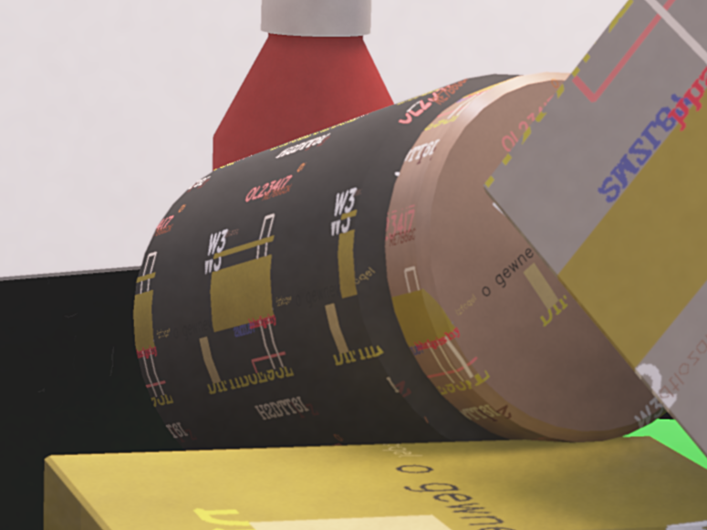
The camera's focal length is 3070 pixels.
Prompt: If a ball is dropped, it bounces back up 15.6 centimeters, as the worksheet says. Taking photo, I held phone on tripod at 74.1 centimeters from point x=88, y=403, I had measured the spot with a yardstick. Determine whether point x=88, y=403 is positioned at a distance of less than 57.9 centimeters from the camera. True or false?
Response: false

